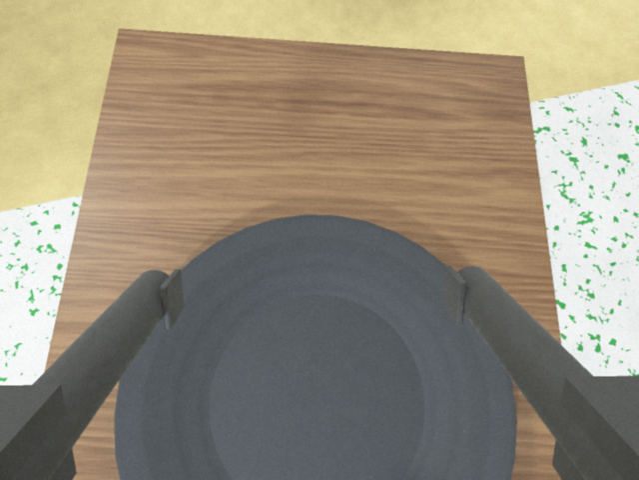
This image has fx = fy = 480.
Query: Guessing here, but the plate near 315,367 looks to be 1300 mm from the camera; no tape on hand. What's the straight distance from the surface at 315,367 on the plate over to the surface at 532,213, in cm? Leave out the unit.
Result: 18.9
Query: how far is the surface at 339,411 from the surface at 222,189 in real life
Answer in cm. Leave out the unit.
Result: 16.6
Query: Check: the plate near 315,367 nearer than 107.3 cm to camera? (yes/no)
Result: Yes.
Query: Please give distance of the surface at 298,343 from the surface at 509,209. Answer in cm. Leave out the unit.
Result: 17.8
